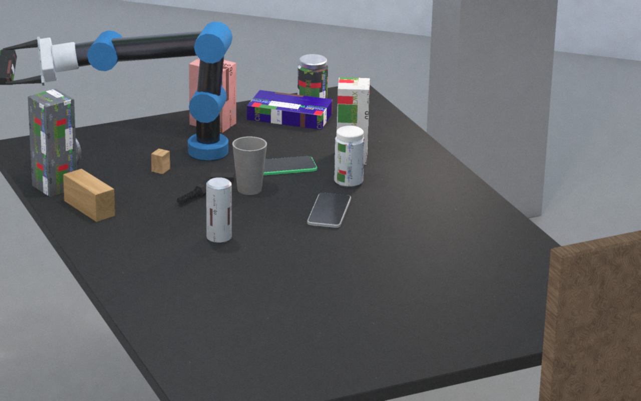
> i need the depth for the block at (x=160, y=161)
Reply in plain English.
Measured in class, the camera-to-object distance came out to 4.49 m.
The block at (x=160, y=161) sits 4.49 m from the camera.
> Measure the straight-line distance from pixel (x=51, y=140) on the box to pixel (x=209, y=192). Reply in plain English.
The segment joining pixel (x=51, y=140) on the box and pixel (x=209, y=192) has a length of 0.41 m.
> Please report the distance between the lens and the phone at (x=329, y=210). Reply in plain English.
In camera coordinates, the phone at (x=329, y=210) has a depth of 4.34 m.
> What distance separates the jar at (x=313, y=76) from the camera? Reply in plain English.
The z-distance from the camera to the jar at (x=313, y=76) is 4.82 m.
